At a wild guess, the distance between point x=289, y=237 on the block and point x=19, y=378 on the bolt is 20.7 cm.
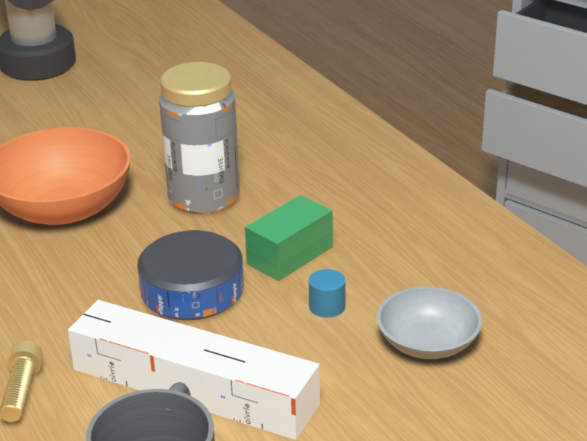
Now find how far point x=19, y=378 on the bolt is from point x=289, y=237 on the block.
Roughly 24.7 cm.
